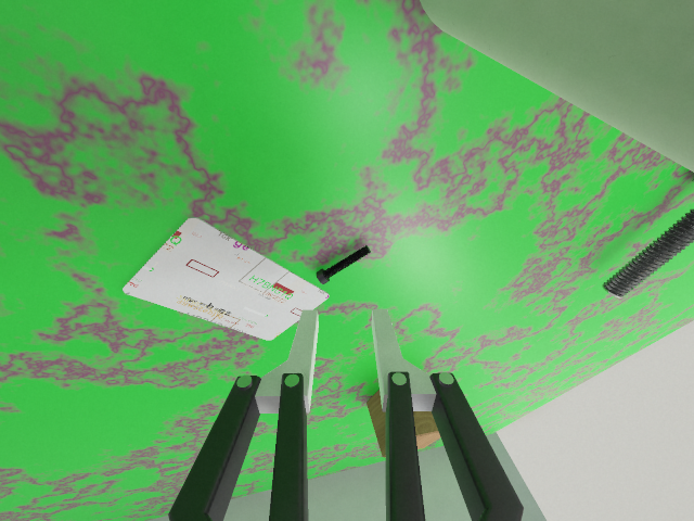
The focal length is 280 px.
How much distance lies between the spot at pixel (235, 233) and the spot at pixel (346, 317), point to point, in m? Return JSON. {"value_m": 0.096}
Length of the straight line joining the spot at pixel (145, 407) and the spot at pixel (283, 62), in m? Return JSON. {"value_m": 0.235}
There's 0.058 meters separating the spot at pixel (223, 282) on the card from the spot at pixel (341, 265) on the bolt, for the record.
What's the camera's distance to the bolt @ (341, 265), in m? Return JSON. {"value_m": 0.142}
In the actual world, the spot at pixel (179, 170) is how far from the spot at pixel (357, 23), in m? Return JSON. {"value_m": 0.074}
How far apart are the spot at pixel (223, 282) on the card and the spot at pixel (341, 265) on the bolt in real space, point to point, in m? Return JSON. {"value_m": 0.058}
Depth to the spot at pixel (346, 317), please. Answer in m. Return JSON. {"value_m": 0.185}
